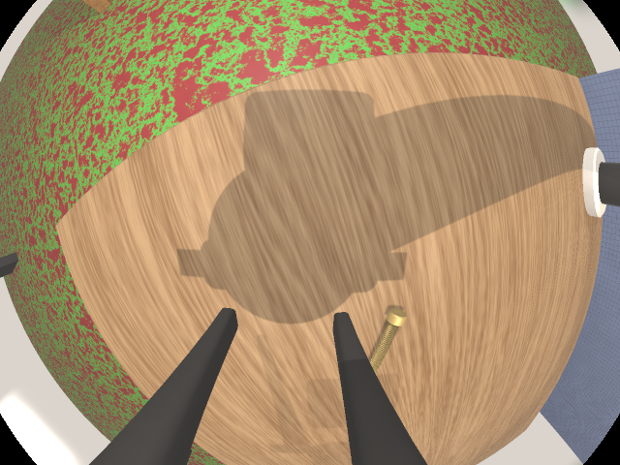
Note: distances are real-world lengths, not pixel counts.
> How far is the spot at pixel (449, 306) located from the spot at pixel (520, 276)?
roughly 8.5 cm
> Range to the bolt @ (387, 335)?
roughly 12.2 cm
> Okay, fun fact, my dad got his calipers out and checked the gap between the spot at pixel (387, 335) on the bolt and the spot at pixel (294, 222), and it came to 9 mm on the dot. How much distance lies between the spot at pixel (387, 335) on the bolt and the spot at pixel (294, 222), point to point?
Roughly 9 cm. The 9 mm figure must have the wrong number or unit.
